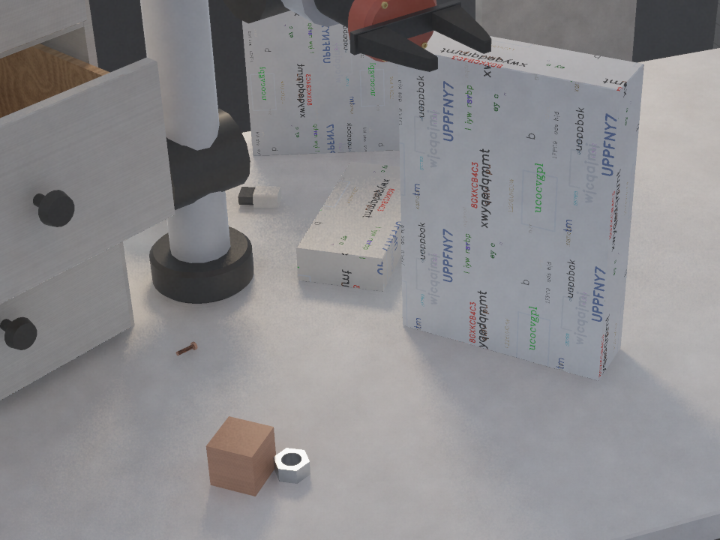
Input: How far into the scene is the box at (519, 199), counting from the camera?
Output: roughly 1158 millimetres
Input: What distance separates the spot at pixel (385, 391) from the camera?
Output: roughly 1207 millimetres
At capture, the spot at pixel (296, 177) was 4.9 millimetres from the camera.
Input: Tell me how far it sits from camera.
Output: It looks closer to 1539 millimetres, so I'd double-check that 4.9 millimetres.
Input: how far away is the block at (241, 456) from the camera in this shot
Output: roughly 1081 millimetres
